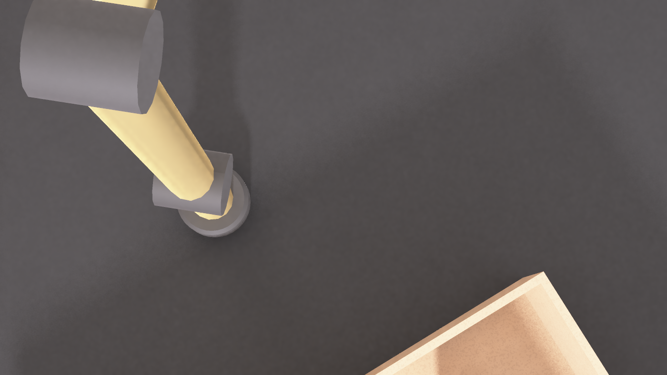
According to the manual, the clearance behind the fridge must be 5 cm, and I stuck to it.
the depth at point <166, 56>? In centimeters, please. 119.3
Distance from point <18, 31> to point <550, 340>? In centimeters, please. 66.2
